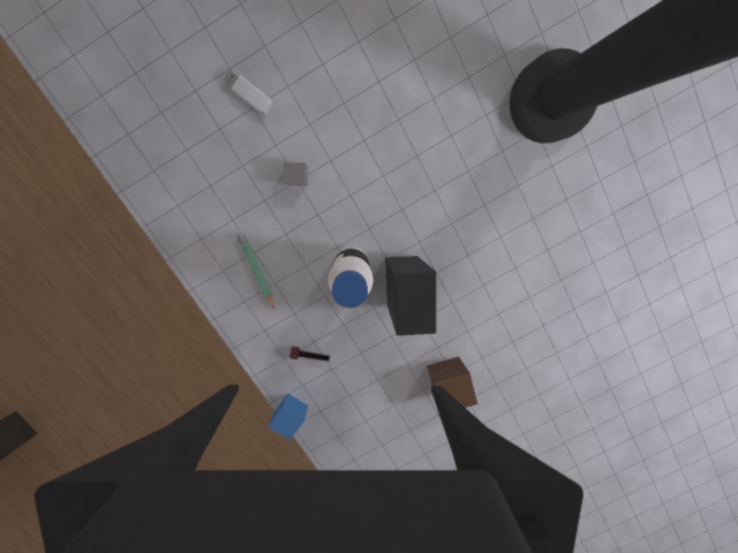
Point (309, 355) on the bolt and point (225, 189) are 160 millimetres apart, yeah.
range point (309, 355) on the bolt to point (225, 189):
160 millimetres.
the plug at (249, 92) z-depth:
256 millimetres.
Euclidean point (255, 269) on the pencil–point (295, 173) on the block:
88 millimetres.
